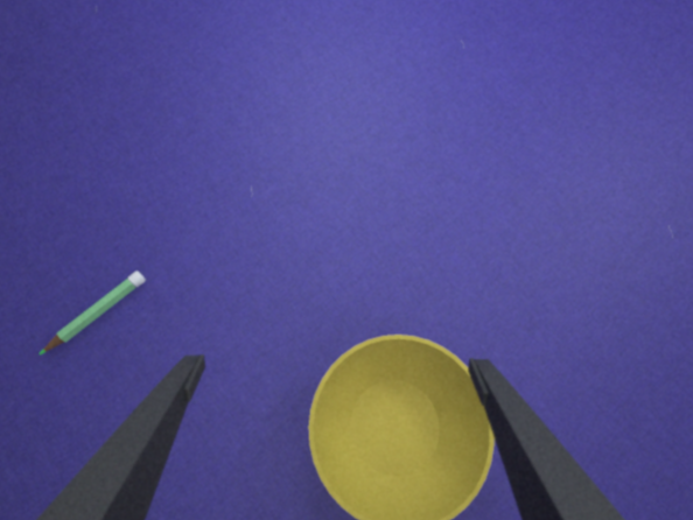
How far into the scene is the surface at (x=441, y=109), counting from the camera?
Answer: about 44.4 cm
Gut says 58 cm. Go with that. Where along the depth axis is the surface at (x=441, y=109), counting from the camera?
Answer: about 44.4 cm
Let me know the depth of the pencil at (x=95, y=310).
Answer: about 36.3 cm
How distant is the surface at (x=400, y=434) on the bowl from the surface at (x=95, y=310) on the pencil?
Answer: about 25 cm
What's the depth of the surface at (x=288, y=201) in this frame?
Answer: about 40.9 cm
